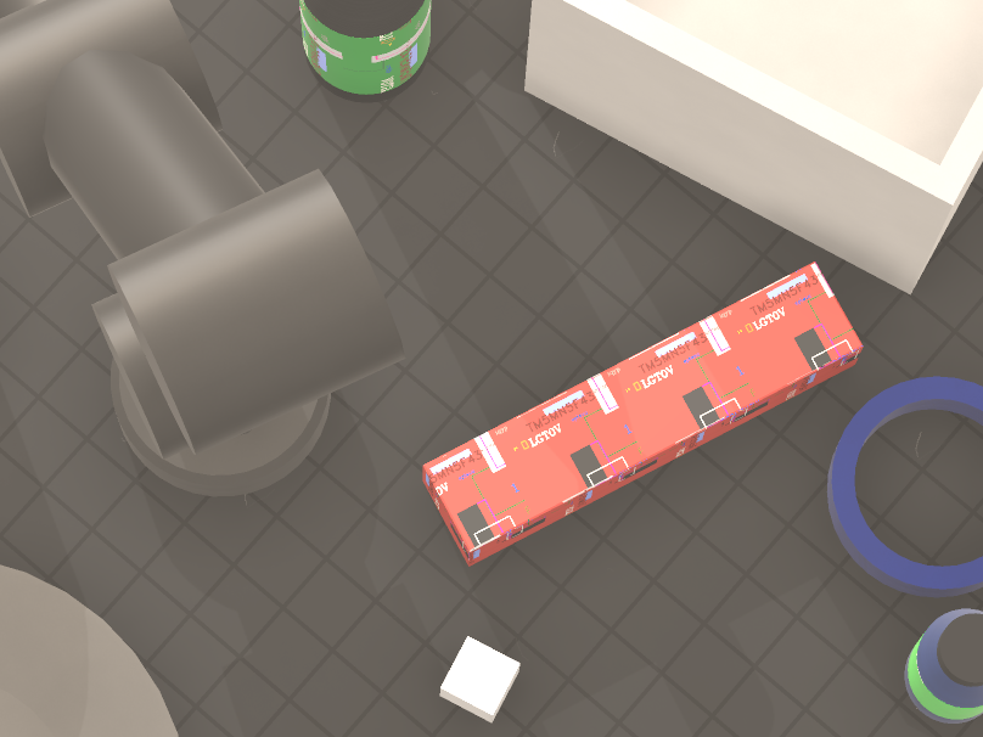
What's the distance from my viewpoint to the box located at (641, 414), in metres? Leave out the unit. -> 2.04
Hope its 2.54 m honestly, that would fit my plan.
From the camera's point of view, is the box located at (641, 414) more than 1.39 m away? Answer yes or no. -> yes
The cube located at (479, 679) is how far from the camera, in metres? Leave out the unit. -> 2.03
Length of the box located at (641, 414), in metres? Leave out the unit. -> 0.2
